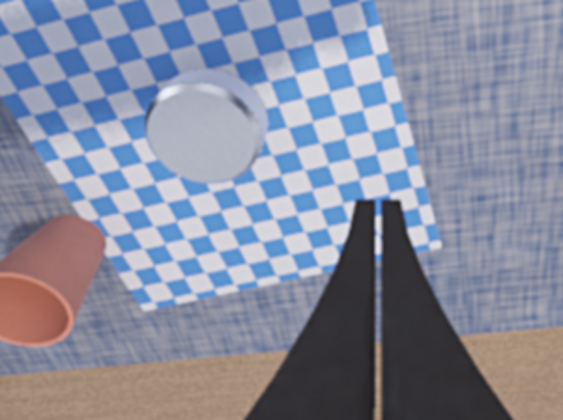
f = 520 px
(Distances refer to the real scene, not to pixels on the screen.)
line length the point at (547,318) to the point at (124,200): 41.4 centimetres
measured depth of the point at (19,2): 39.5 centimetres
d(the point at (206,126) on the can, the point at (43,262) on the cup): 16.6 centimetres
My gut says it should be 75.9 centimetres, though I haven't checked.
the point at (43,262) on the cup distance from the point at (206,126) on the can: 16.6 centimetres
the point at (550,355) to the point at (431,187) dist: 164 centimetres
